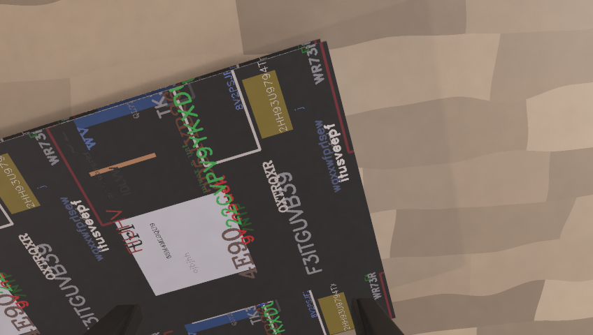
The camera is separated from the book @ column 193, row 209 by 7 inches.
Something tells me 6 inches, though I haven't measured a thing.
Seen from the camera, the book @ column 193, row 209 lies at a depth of 7 inches.
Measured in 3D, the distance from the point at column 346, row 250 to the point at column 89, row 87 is 6 inches.
